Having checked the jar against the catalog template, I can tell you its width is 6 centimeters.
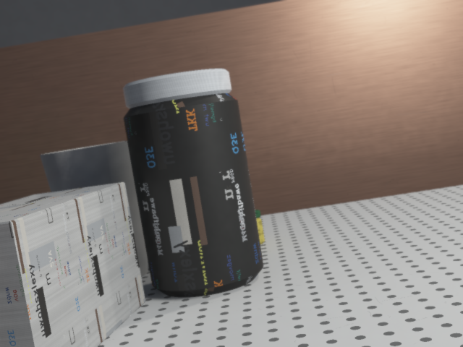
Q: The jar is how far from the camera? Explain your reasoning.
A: Real size = 6.0 cm (your figure)
Edges: (136, 193), (249, 174)
Size in pixels = √((249 − 136)² + (193 − 174)²) = 115 px
Focal length ≈ 630 px
Depth = focal length × real size / size in pixels = 630 × 6.0 / 115 = 32.9 cm
